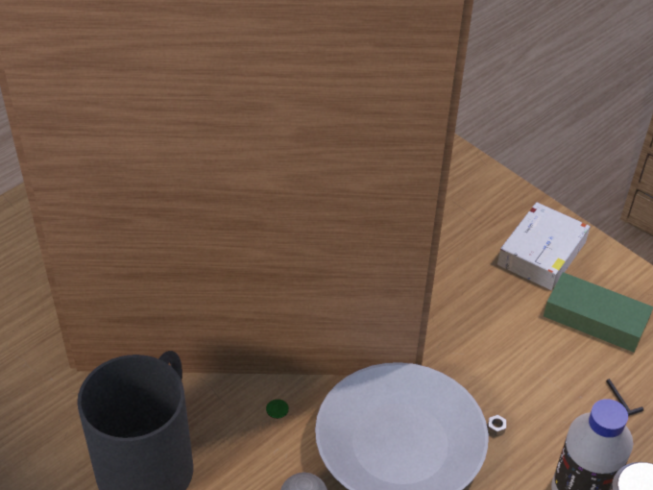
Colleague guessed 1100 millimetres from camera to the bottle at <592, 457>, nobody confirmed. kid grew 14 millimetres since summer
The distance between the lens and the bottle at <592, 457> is 940 millimetres.
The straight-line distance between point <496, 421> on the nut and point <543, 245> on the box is 218 millimetres.
